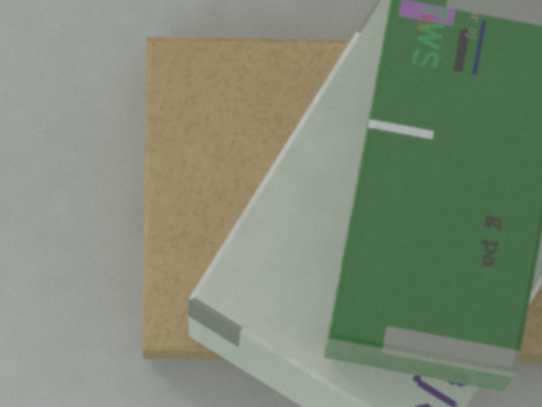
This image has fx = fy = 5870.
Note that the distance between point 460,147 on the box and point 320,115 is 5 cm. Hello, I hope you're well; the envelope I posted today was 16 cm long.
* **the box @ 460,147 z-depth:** 99 cm
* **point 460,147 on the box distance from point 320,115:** 5 cm
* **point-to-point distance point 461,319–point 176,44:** 15 cm
